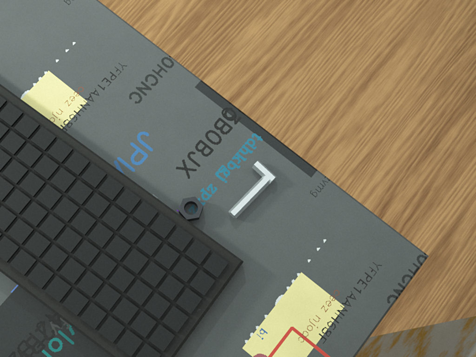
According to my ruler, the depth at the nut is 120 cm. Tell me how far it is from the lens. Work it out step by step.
Distance from the camera ≈ 120.0 cm, as given
Answer: 120.0 cm
